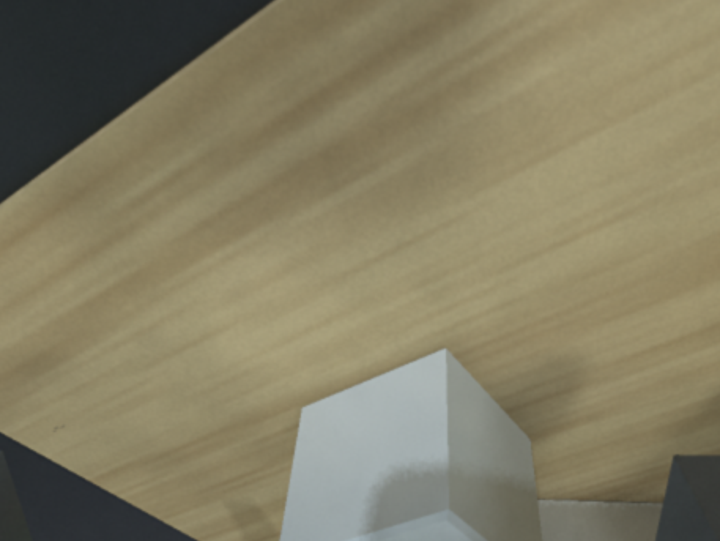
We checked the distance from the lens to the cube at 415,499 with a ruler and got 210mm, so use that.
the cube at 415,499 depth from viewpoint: 210mm
